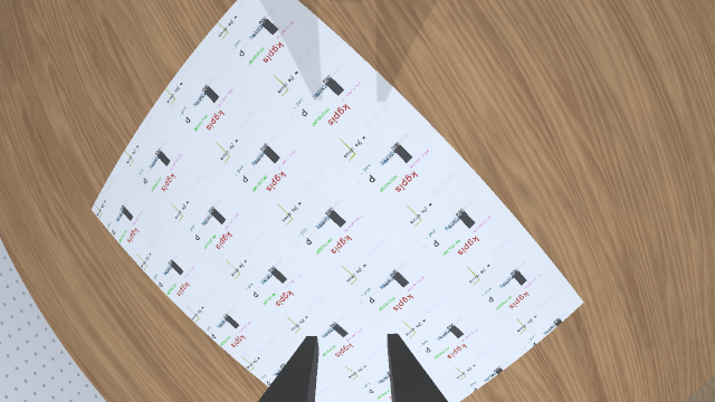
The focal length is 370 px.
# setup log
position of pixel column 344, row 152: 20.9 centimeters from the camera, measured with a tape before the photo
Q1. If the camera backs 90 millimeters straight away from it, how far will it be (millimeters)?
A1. 299 millimeters

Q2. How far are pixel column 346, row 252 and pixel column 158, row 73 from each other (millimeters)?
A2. 169 millimeters

